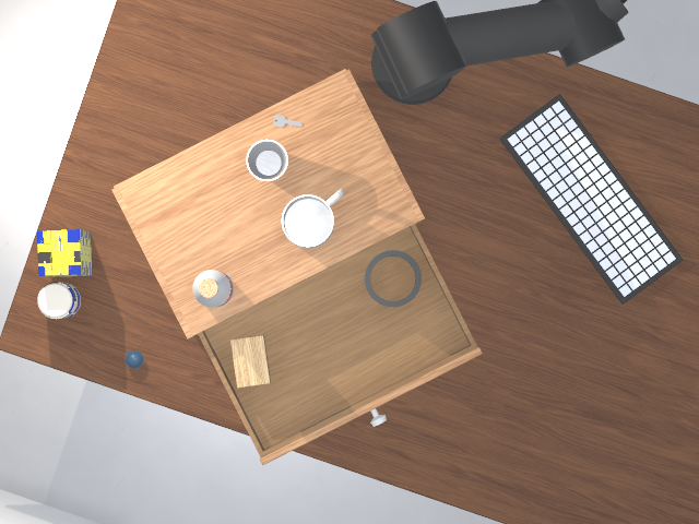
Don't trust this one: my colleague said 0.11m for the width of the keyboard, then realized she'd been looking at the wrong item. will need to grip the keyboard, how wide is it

approx. 0.13m

